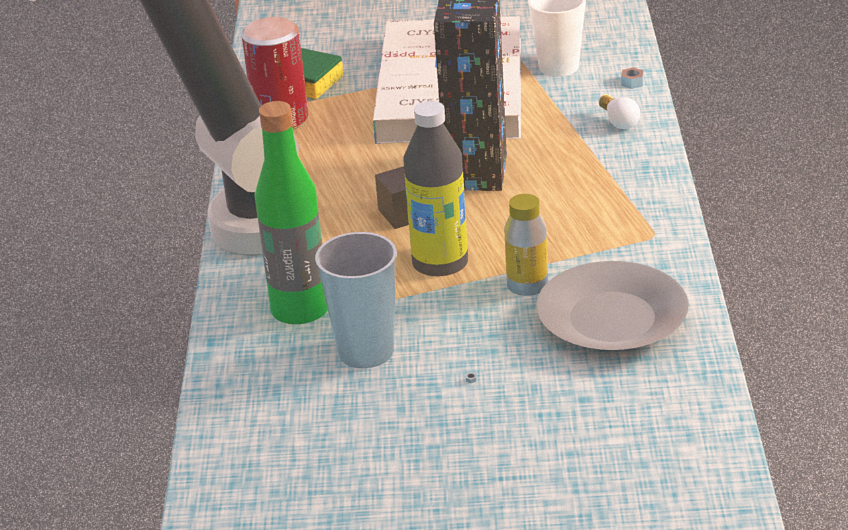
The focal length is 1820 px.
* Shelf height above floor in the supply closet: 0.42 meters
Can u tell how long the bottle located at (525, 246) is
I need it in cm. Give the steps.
Depth ~ 182.2 cm
Endpoints: (523, 193), (528, 295)
Apparent size = sqrt((528 - 523)**2 + (295 - 193)**2) = 102 px
Physical size = depth * apparent size / focal length = 182.2 * 102 / 1820 = 10.2 cm
